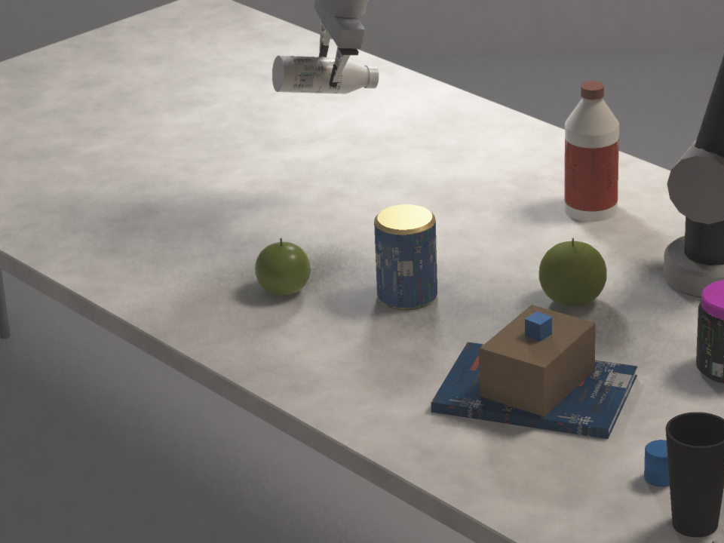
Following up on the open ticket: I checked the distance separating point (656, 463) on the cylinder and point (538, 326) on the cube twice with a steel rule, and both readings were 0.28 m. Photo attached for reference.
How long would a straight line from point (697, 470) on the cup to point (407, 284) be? 0.72 m.
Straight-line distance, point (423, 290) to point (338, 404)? 0.3 m.
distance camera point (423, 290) 3.33 m.
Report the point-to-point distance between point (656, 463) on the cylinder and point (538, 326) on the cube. 0.28 m.
